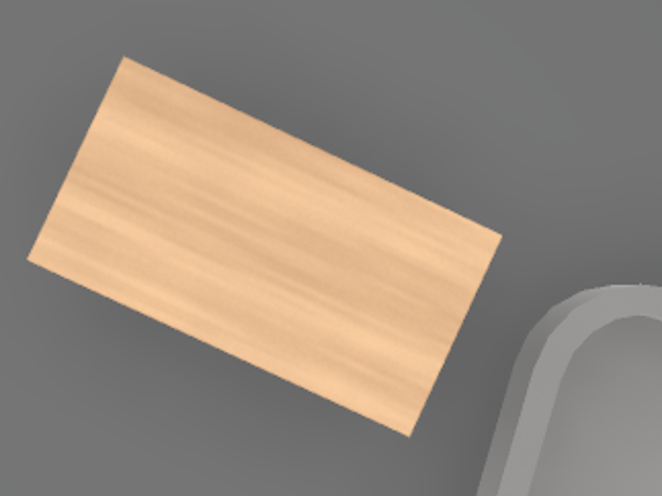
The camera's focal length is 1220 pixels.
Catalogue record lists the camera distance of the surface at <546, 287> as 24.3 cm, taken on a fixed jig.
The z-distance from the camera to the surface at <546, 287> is 24.3 cm.
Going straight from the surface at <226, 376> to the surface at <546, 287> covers 6.6 cm.
